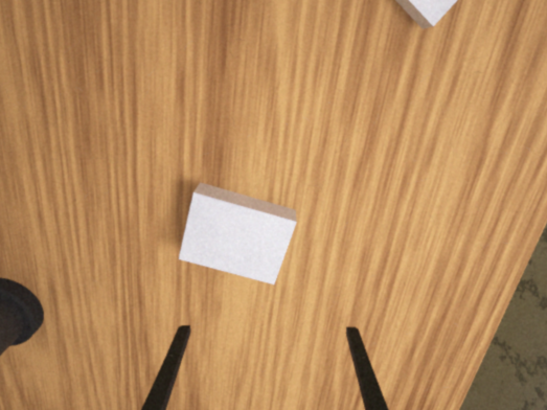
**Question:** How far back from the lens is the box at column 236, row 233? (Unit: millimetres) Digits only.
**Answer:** 349

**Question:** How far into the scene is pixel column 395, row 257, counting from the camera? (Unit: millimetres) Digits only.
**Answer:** 390

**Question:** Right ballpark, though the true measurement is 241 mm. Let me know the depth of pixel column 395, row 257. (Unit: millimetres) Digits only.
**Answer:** 241

